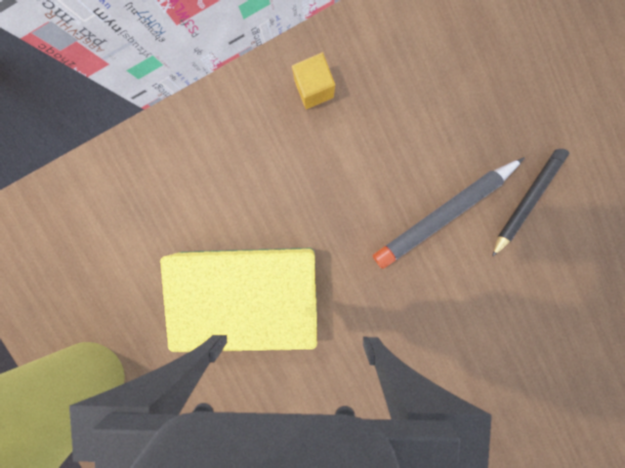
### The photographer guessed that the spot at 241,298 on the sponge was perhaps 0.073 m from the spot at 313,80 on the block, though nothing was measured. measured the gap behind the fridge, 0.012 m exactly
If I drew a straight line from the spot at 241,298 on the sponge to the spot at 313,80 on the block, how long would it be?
approximately 0.164 m

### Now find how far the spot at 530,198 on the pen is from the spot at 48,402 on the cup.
approximately 0.363 m

